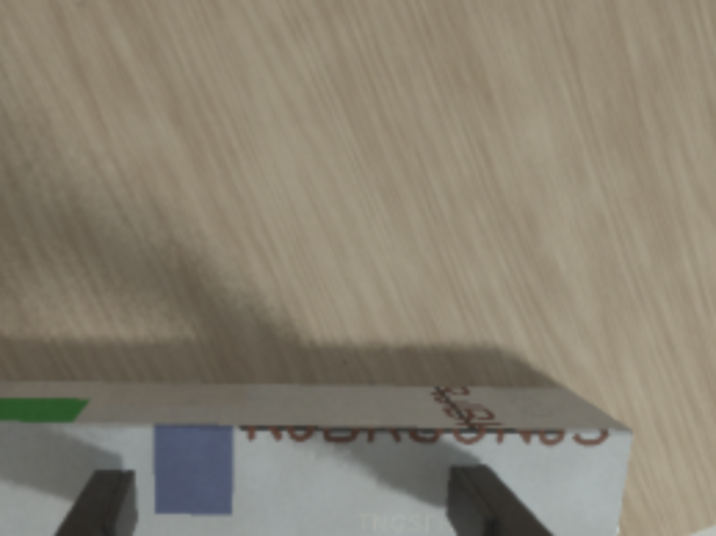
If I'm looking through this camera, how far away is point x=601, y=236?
181 mm
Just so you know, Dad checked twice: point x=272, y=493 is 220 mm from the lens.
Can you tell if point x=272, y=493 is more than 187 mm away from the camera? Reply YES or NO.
YES
